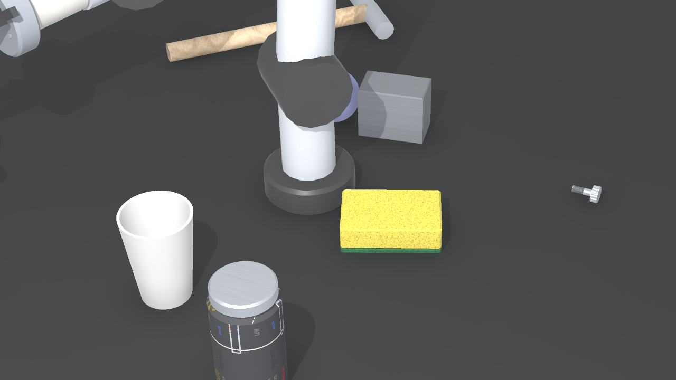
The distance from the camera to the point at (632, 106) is 155 cm.
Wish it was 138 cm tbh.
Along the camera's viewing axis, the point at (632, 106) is 155 cm out.
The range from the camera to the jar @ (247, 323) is 111 cm.
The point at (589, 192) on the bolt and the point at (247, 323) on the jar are 48 cm apart.
